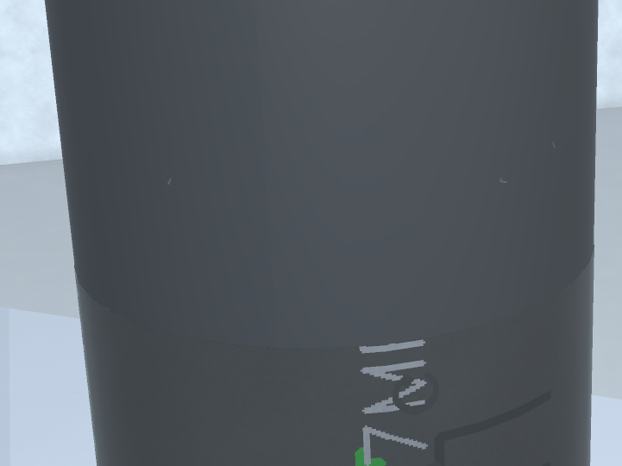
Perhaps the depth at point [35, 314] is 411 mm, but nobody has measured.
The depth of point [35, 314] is 638 mm.
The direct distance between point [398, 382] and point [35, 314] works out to 427 mm.
